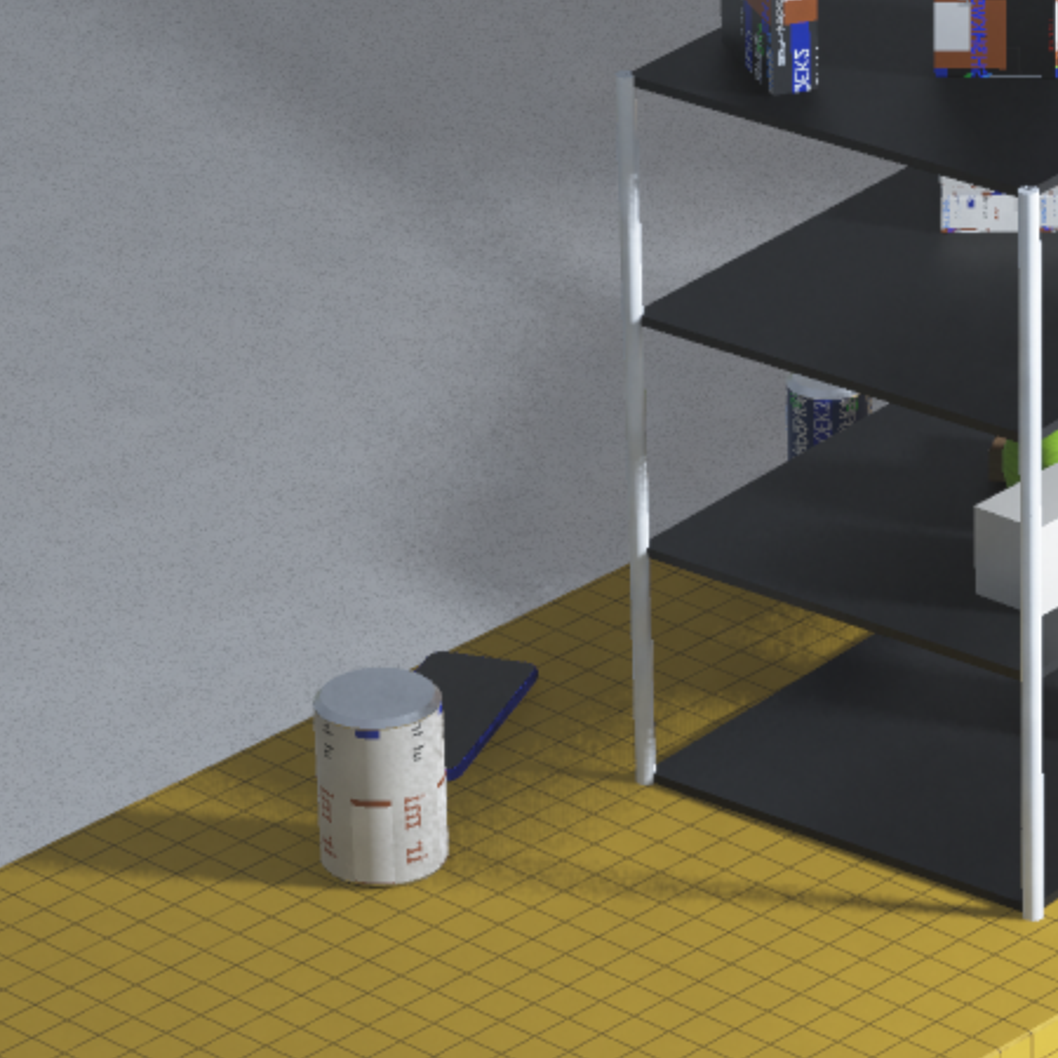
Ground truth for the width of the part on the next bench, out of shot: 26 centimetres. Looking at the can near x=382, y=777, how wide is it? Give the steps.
Distance ~ 452.7 cm
Edge pixels: (318, 780), (443, 775)
Size in the image = sqrt((443 - 318)**2 + (780 - 775)**2) = 125 px
Focal length ~ 7870 px
Actual size = distance * size in the image / focal length = 452.7 * 125 / 7870 = 7.2 cm
